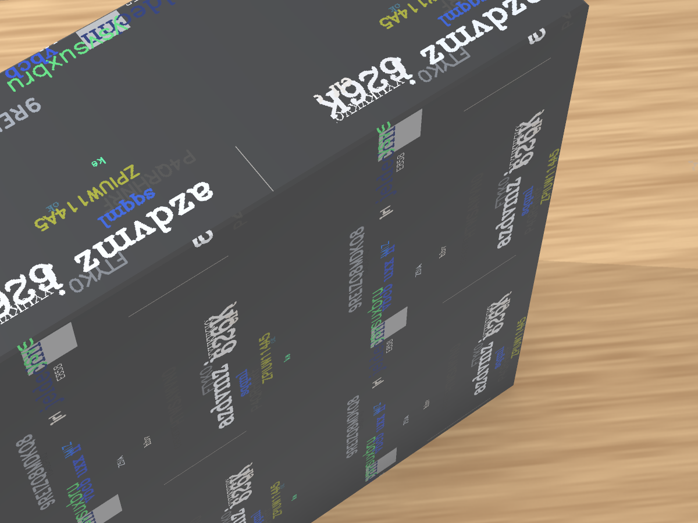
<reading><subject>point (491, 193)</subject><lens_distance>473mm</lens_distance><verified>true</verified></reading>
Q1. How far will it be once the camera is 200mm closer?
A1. 273mm

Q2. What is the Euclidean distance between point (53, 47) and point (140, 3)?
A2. 24mm

